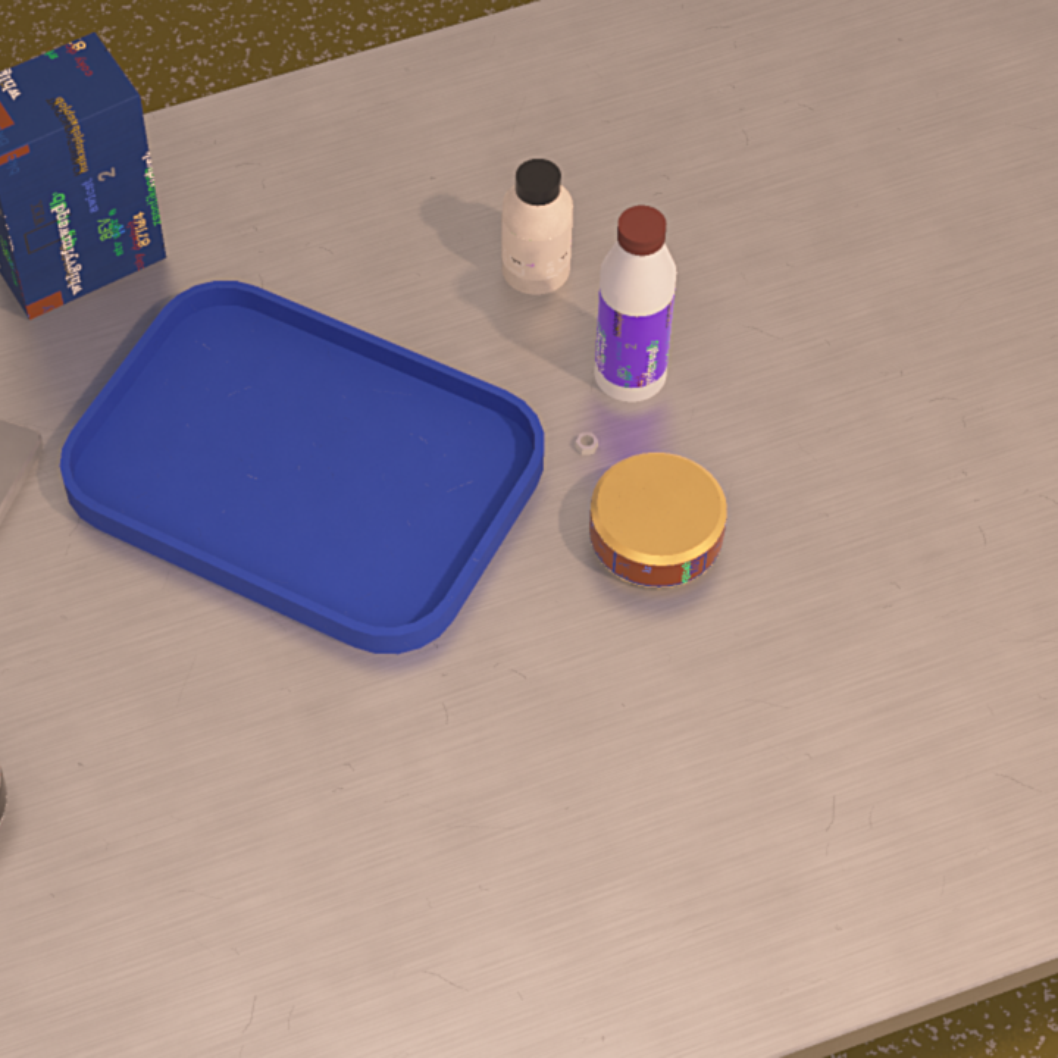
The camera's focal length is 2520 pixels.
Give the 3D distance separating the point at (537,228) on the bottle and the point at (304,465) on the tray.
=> 0.22 meters.
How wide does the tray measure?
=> 0.29 meters.
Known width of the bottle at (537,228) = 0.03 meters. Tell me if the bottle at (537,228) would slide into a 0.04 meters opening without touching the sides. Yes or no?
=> Yes.
